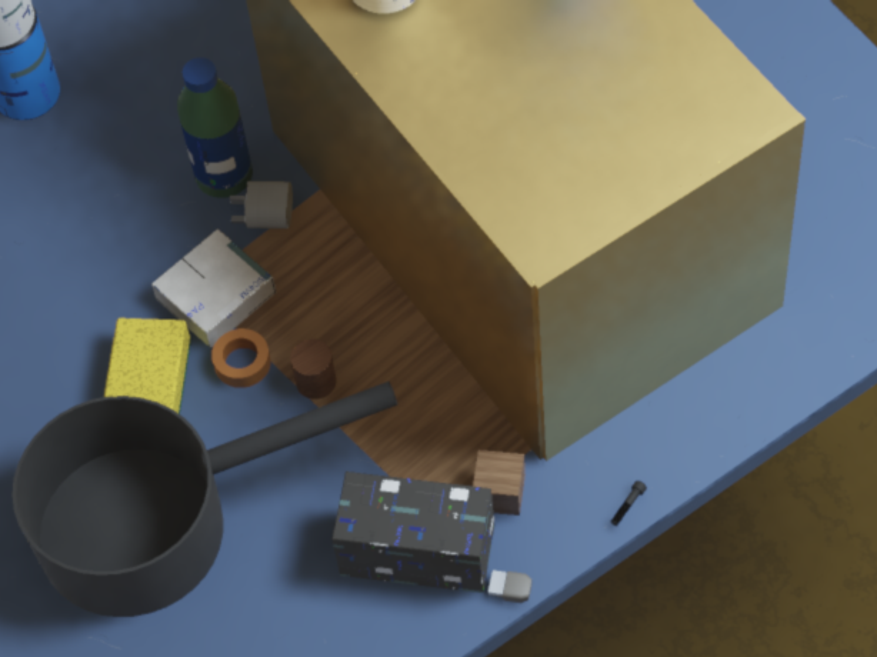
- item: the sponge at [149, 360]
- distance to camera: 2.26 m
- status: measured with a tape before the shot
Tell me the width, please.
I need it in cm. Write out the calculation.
Depth = 226.0 cm (your figure)
Edge pixels: (112, 355), (186, 368)
Size in the image = √((186 - 112)² + (368 - 355)²) = 75 px
Focal length ≈ 2510 px
Actual size = depth · size in the image / focal length = 226.0 · 75 / 2510 = 6.8 cm
